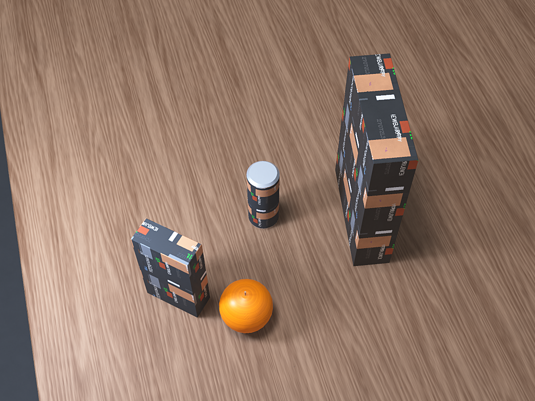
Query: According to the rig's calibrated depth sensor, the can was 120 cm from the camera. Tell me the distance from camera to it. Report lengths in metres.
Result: 1.2 m
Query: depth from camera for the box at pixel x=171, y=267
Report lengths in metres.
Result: ~1.086 m
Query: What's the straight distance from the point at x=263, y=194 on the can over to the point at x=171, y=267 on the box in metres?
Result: ~0.205 m
